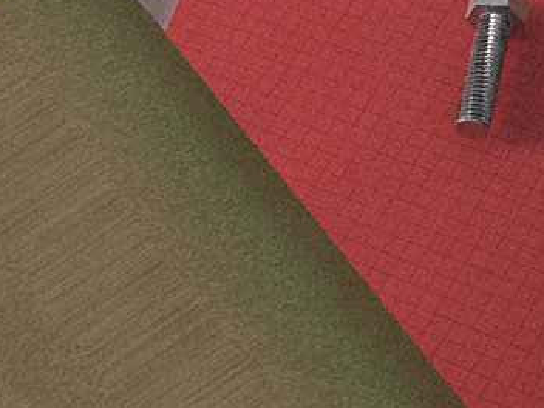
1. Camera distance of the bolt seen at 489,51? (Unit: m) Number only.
0.984
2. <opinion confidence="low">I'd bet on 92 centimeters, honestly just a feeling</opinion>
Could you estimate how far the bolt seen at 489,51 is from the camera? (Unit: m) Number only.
0.984
